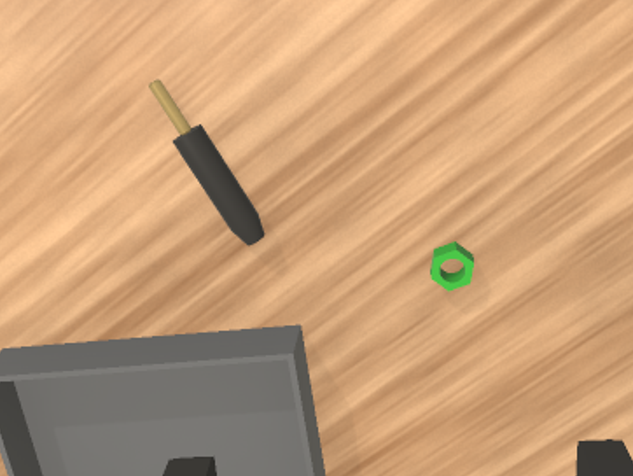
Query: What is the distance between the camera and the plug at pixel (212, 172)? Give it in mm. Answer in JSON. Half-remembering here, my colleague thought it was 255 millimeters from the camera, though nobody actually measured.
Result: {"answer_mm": 247}
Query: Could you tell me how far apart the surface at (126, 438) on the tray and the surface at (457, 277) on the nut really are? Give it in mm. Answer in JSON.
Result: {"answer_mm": 133}
